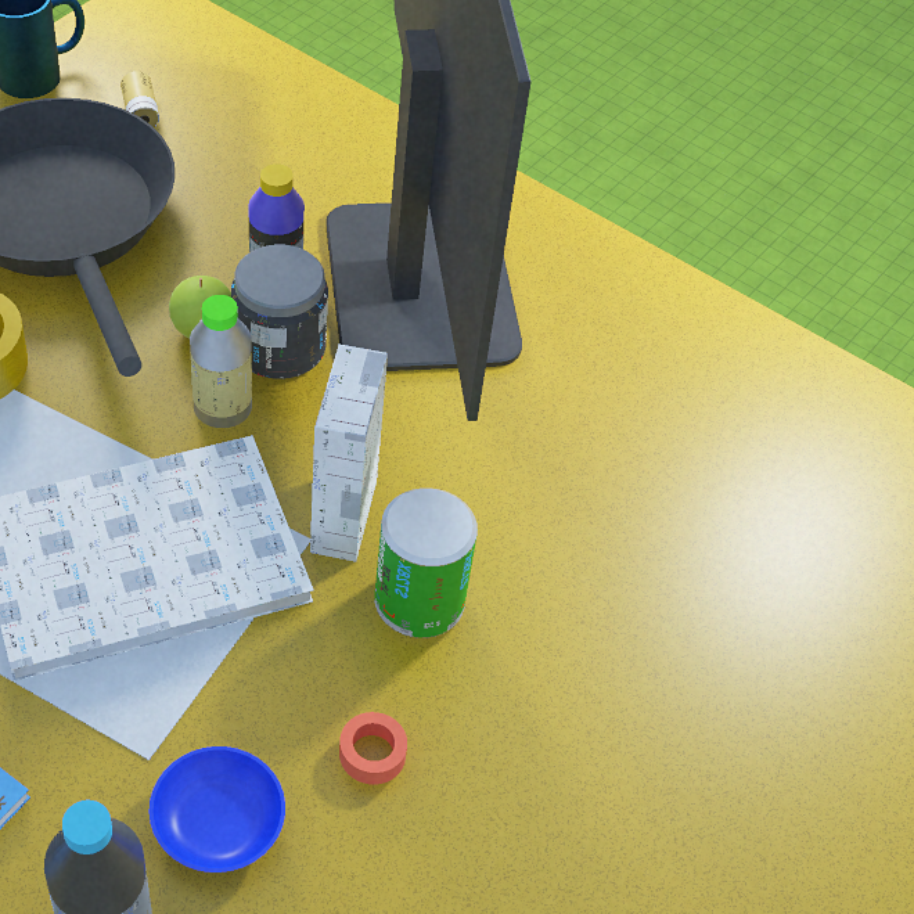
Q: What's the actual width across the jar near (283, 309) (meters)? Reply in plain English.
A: The jar near (283, 309): about 0.08 m.
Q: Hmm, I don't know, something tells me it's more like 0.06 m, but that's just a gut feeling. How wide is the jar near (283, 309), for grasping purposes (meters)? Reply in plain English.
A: About 0.08 m.
